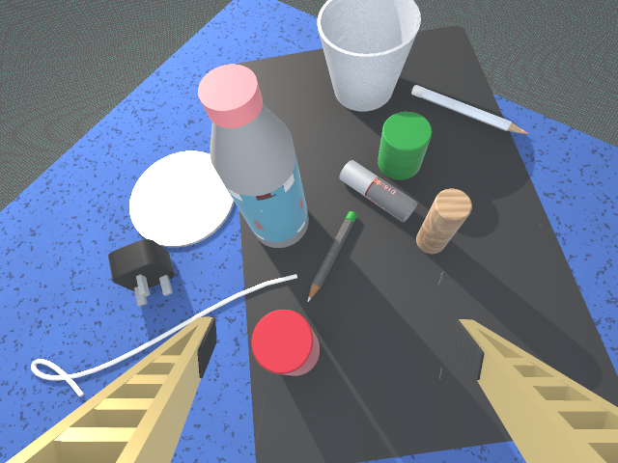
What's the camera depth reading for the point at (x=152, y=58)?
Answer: ~1.574 m
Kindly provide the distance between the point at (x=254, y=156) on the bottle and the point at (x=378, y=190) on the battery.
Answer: ~0.14 m
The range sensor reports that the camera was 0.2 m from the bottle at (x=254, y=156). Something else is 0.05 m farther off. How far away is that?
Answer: 0.25 m
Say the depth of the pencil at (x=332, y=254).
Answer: ~0.3 m
